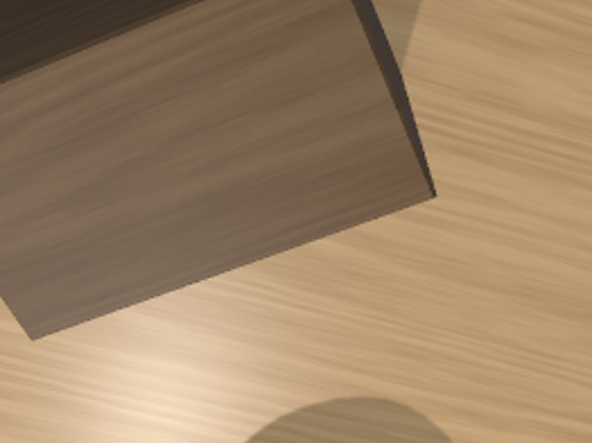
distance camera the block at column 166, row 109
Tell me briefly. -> 16.8 centimetres or so.
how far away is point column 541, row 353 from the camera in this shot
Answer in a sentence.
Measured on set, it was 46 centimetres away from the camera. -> The stated value is 46 centimetres.
